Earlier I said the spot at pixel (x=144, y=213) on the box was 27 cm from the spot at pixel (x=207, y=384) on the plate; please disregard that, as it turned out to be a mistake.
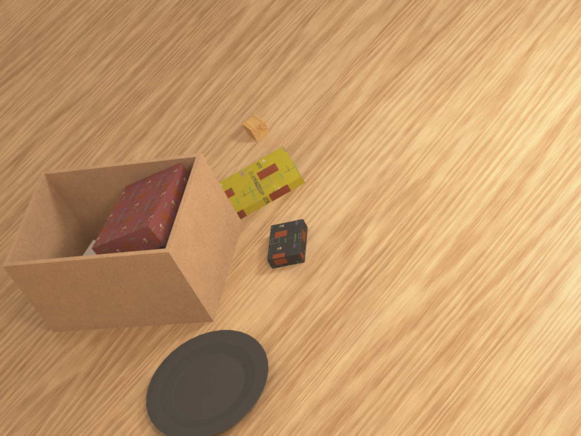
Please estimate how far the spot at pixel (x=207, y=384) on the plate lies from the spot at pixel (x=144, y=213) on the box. 36 cm
